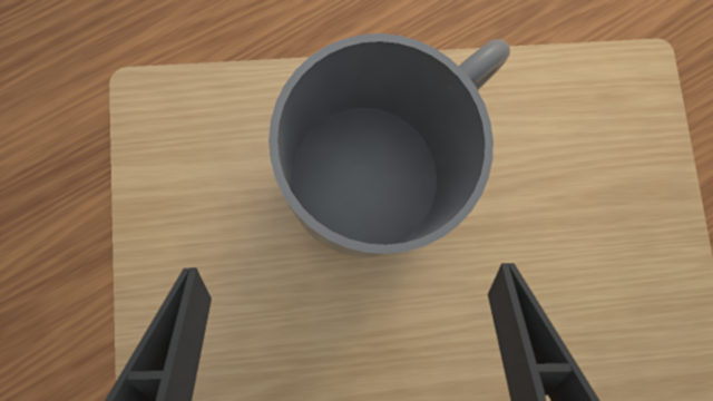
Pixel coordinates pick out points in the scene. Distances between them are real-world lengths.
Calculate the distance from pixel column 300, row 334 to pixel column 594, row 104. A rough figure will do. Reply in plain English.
Straight line: 0.2 m.
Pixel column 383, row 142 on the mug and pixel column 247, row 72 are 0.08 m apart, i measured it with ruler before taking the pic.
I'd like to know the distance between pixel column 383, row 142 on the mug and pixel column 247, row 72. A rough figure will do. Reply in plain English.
It comes to 0.08 m.
